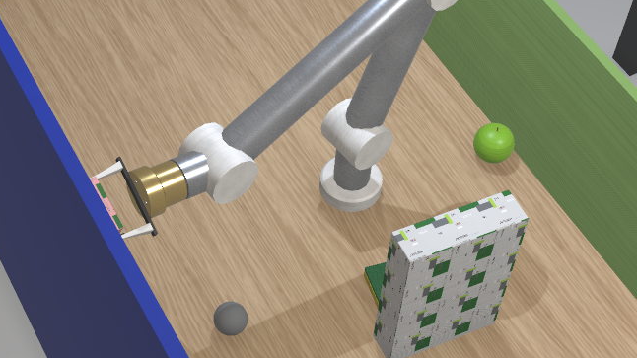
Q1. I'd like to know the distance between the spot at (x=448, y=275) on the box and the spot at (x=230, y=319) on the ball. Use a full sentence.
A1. Measured in 3D, the distance from the spot at (x=448, y=275) on the box to the spot at (x=230, y=319) on the ball is 0.4 m.

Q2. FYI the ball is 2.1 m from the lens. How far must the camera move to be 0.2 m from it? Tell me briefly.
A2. It works out to 1.9 m.

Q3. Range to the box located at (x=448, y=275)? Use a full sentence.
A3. The box located at (x=448, y=275) is at a depth of 1.9 m.

